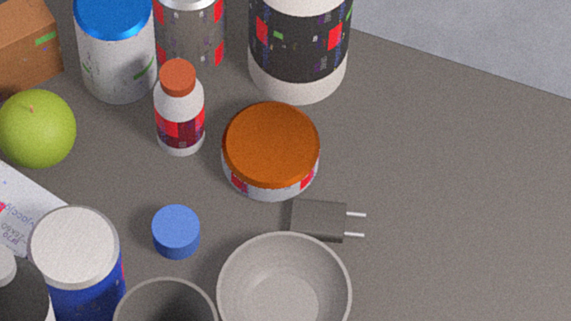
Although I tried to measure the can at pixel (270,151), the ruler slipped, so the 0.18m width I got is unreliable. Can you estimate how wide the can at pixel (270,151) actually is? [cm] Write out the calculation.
Distance from the camera ≈ 163.6 cm
Edge pixels: (221, 151), (319, 151)
Apparent size = 319 - 221 = 98 px
Focal length ≈ 1910 px
Physical size = distance from the camera * apparent size / focal length = 163.6 * 98 / 1910 = 8.4 cm
